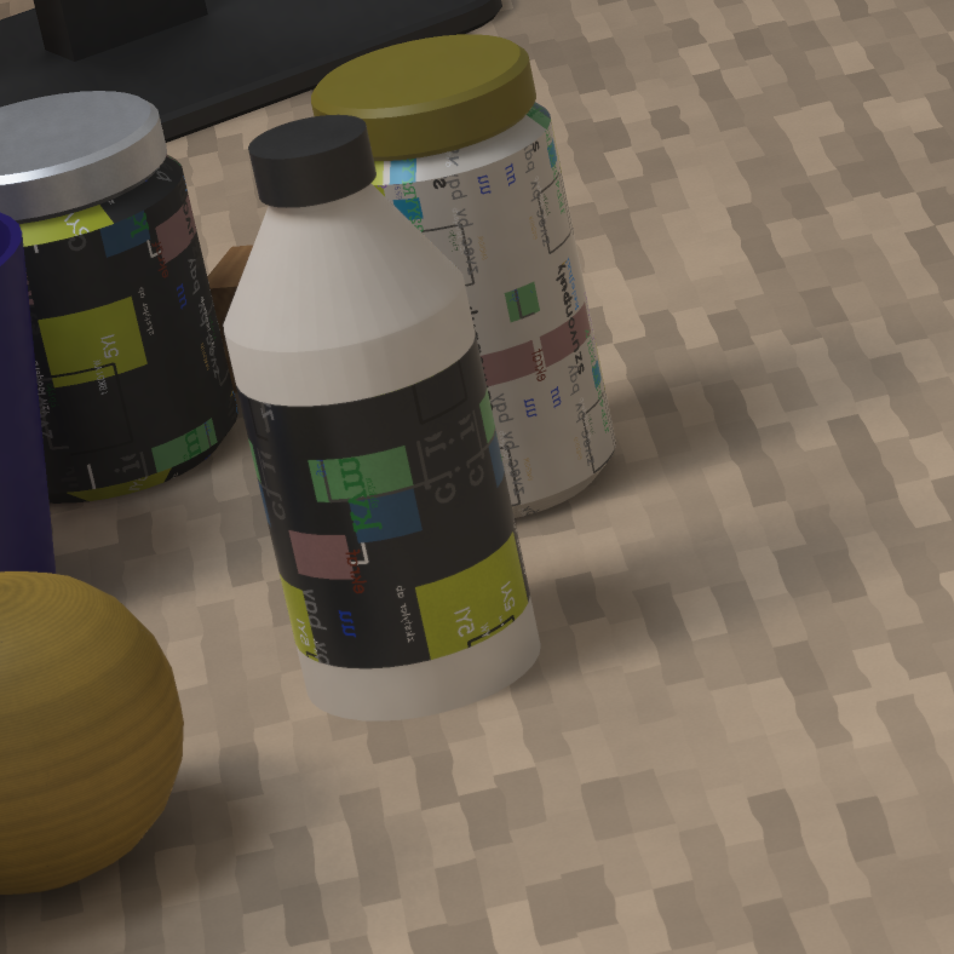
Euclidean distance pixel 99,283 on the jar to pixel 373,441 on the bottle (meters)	0.2
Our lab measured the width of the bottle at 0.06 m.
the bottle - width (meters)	0.06
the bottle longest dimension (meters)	0.15
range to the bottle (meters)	1.27
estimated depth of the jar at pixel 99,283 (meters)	1.44
